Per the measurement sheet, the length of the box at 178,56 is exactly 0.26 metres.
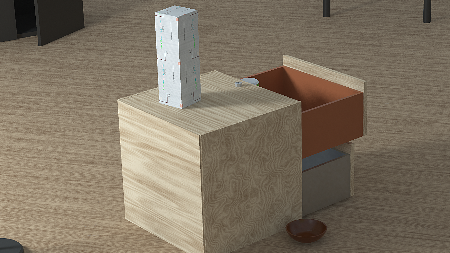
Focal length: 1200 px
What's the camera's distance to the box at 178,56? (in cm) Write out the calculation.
Real size ≈ 26.0 cm, as given
Edges: (175, 5), (179, 108)
Size in the image = √((179 - 175)² + (108 - 5)²) = 103 px
Distance = focal length · real size / size in the image = 1200 · 26.0 / 103 = 302.9 cm
